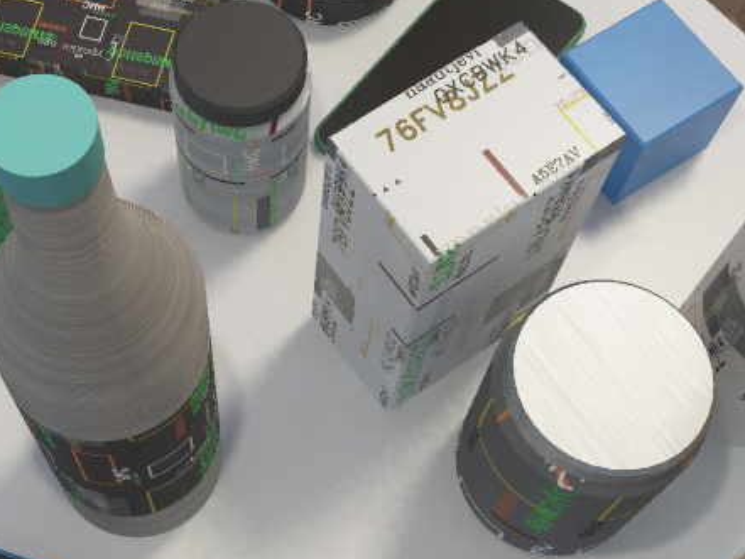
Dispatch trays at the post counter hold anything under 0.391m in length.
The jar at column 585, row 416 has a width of 0.08m.
